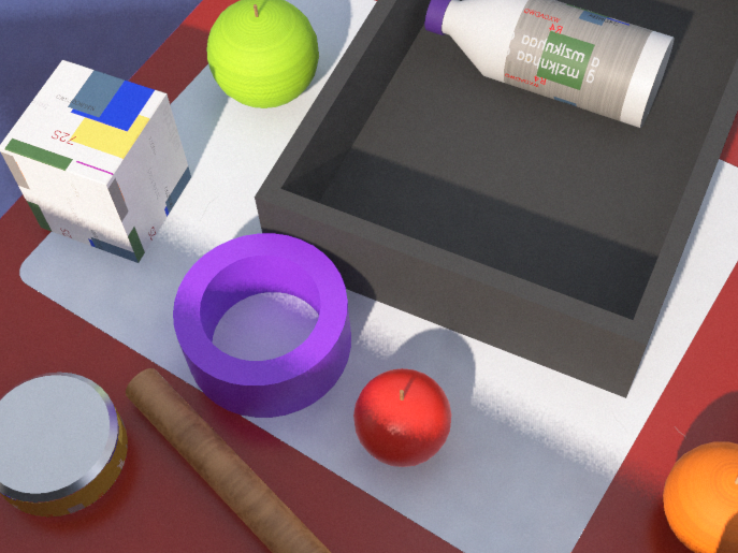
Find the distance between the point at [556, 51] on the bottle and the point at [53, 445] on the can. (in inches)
That's roughly 16.8 inches.
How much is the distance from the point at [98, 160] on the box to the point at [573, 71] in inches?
I get 13 inches.
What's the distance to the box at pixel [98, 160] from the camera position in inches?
It's about 28.1 inches away.
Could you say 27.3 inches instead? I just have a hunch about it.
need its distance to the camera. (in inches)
Around 28.1 inches.
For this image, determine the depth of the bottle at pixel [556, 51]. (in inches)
Looks like 31 inches.
